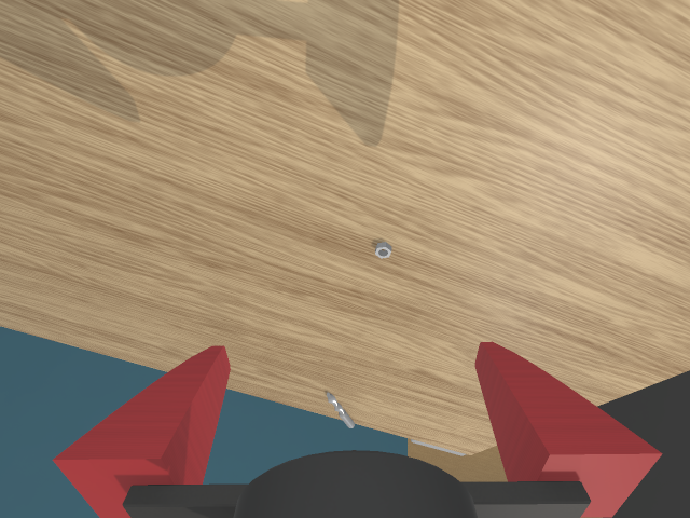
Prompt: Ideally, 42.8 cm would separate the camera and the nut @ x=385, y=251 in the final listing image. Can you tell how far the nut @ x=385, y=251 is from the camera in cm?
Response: about 24.1 cm

